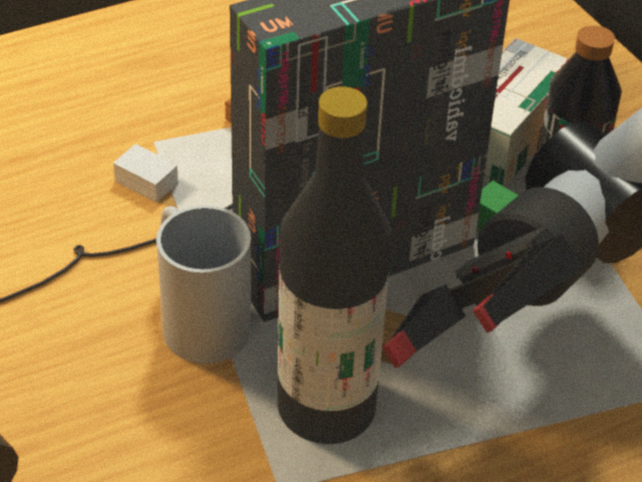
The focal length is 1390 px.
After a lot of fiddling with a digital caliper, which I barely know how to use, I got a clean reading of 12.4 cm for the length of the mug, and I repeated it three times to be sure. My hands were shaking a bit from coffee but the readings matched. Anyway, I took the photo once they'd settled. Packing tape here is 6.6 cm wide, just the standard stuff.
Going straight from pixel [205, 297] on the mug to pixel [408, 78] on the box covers 22.4 cm.
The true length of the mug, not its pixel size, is 12.4 cm.
